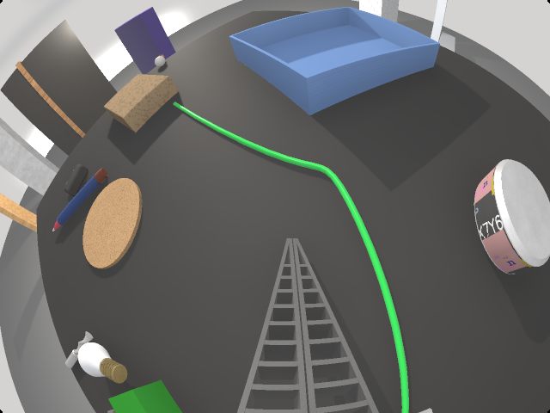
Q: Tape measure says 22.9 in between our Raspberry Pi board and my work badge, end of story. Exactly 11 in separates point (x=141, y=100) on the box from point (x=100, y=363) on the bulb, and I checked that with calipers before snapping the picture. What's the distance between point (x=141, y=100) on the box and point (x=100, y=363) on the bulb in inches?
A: 11
